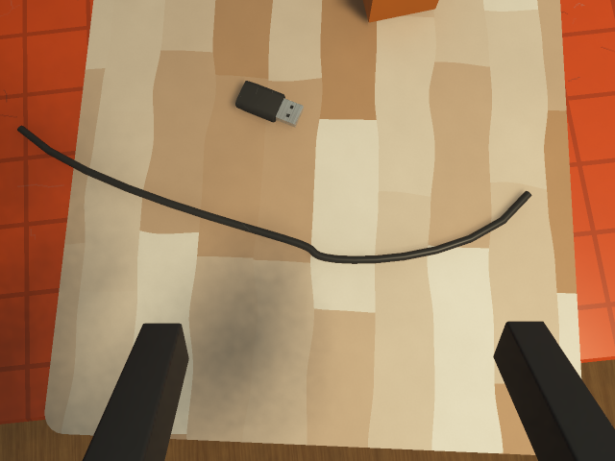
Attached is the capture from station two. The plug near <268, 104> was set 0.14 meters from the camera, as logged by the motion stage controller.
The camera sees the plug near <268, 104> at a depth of 0.14 meters.
